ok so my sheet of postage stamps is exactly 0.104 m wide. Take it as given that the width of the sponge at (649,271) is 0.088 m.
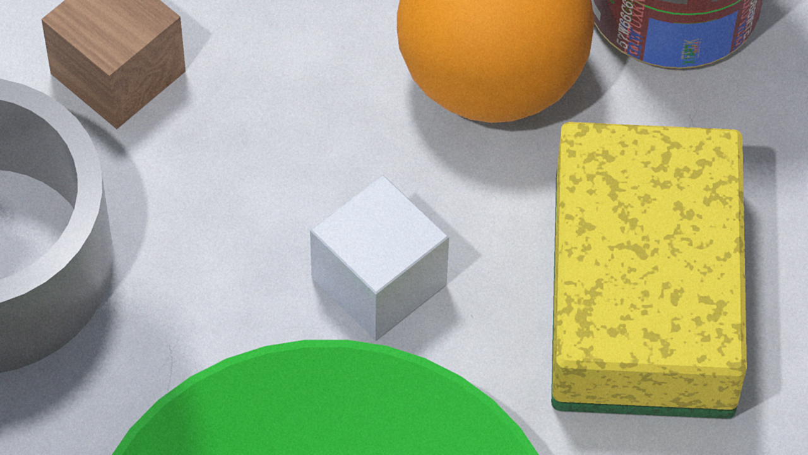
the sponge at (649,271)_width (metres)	0.088
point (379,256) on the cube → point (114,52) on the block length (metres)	0.17
